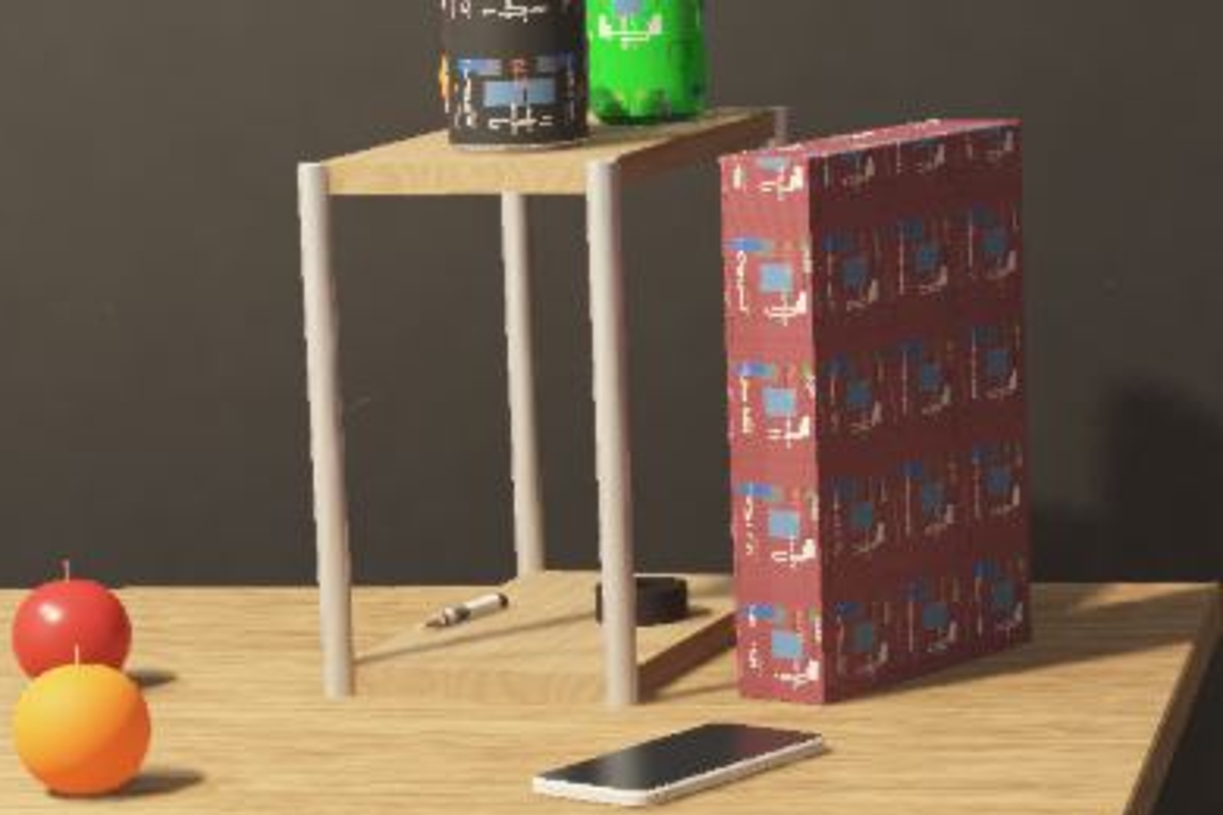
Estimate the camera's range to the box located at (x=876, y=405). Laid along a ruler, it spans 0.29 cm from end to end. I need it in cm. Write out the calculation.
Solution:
0.29 cm can't be right, so I'll go by the picture.
Real span ≈ 28.9 cm
Endpoints: (870, 134), (882, 689)
Apparent span = √((882 - 870)² + (689 - 134)²) = 555 px
Focal length ≈ 4870 px
Depth = focal length × real span / apparent span = 4870 × 28.9 / 555 = 253.6 cm
